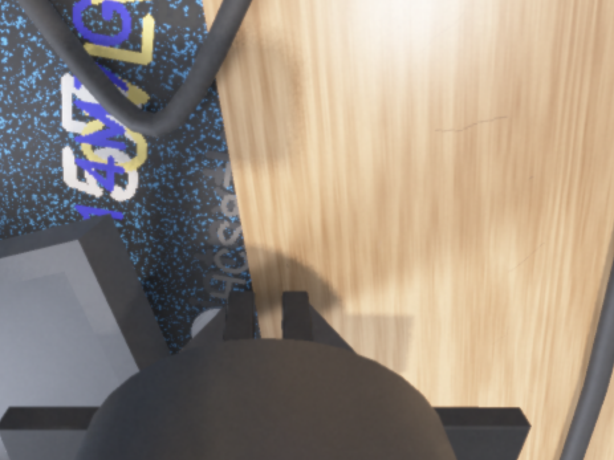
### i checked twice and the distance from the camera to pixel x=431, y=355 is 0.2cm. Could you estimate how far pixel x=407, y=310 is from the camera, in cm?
14.8cm

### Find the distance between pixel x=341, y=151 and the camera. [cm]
12.8cm

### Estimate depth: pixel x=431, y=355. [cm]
About 15.5cm, going by the photo. Is 0.2cm a typo?

